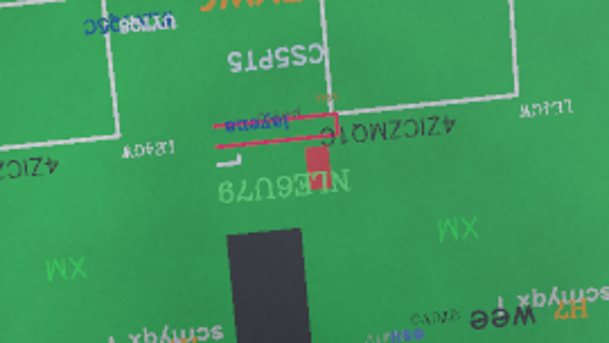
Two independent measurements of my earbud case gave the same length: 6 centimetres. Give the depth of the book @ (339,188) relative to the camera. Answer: 22.1 centimetres
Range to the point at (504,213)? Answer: 22.5 centimetres
